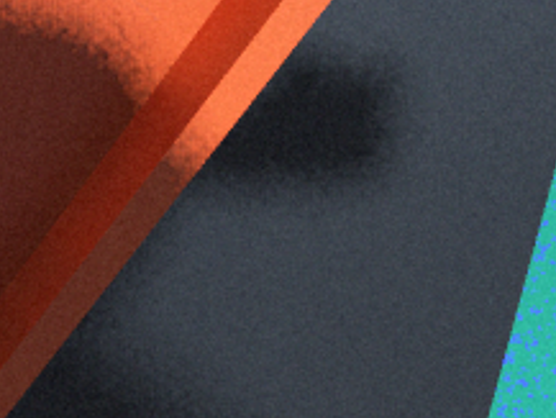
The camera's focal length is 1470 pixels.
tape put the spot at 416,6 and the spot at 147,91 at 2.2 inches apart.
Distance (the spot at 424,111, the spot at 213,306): 2.5 inches.
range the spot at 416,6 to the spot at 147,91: 2.2 inches.
